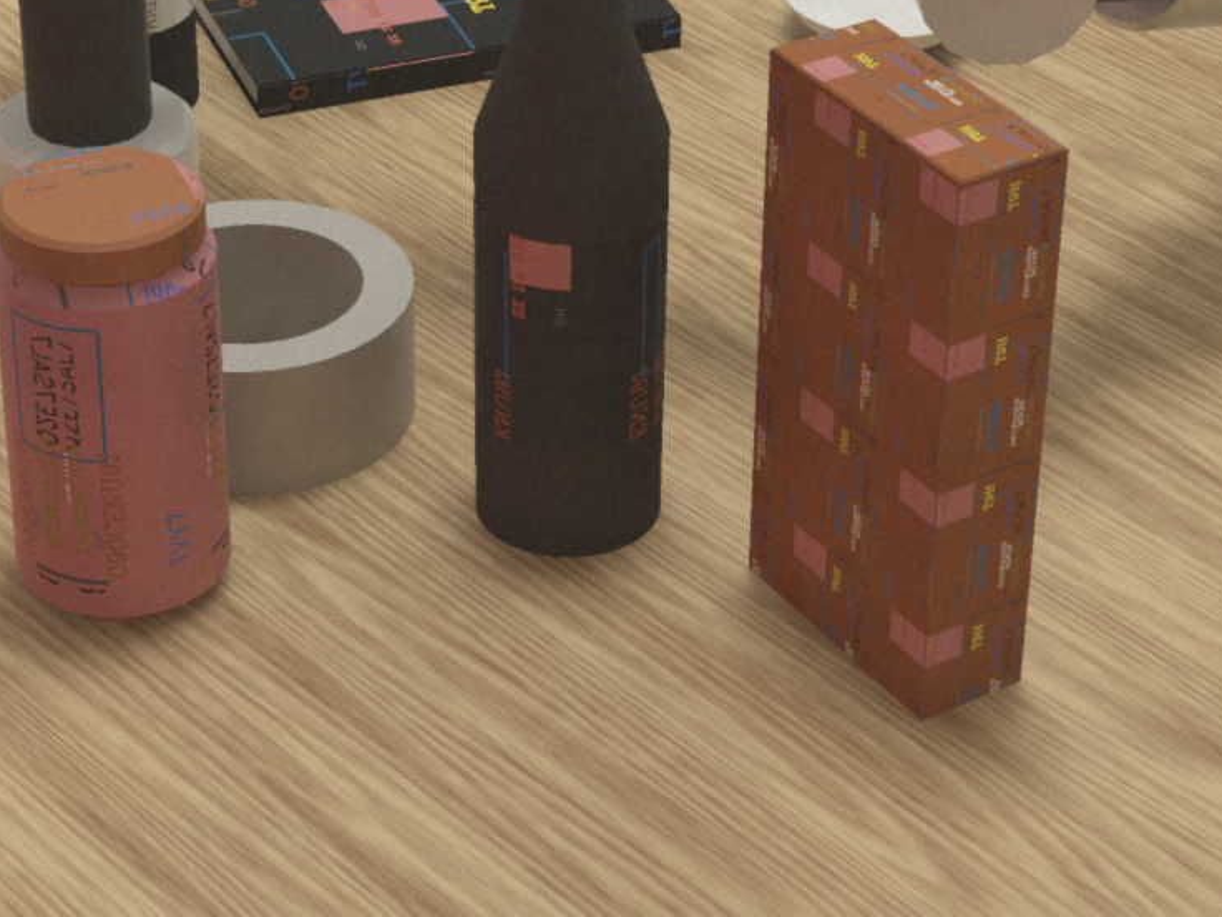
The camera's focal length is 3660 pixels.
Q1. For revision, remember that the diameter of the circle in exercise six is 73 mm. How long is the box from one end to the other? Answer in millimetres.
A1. approx. 197 mm

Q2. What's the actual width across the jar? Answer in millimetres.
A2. approx. 65 mm

